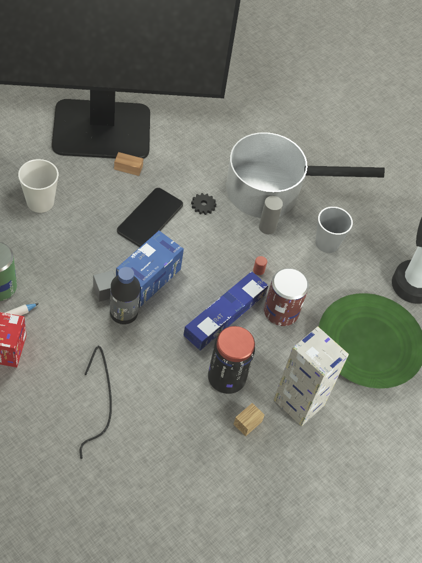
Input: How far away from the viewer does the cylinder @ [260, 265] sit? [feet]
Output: 6.3
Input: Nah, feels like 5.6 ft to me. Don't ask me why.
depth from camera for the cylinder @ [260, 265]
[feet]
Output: 6.3
